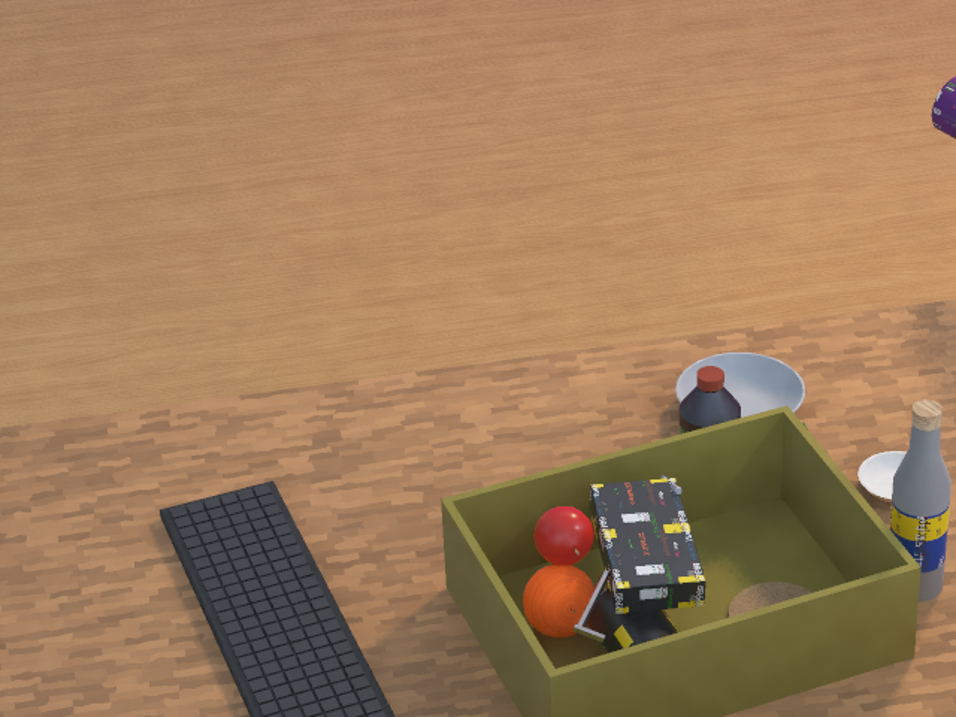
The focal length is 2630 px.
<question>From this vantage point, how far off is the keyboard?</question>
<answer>The distance between the lens and the keyboard is 2.74 metres.</answer>
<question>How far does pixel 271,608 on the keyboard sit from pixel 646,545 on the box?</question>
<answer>Measured point to point, pixel 646,545 on the box and pixel 271,608 on the keyboard are 0.4 metres apart.</answer>
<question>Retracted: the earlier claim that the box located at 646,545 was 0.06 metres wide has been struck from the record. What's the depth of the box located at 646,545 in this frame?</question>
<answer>Along the camera's viewing axis, the box located at 646,545 is 2.67 metres out.</answer>
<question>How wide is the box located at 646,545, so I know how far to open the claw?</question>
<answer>The physical width of the box located at 646,545 comes out to 0.1 metres.</answer>
